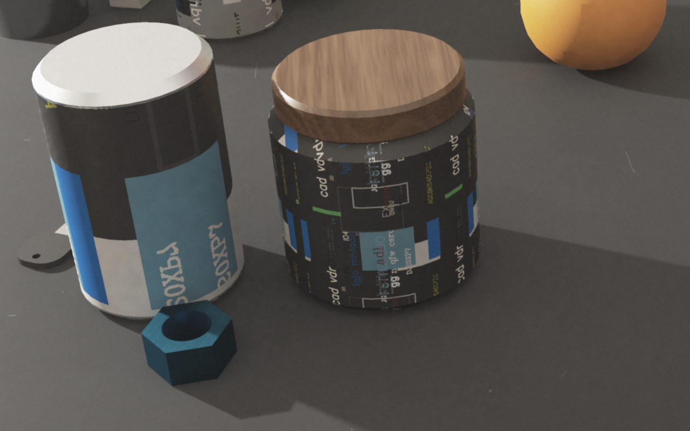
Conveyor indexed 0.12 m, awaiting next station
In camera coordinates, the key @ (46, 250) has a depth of 0.61 m.
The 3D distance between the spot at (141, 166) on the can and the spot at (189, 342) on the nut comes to 0.07 m.
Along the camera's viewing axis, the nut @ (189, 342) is 0.52 m out.
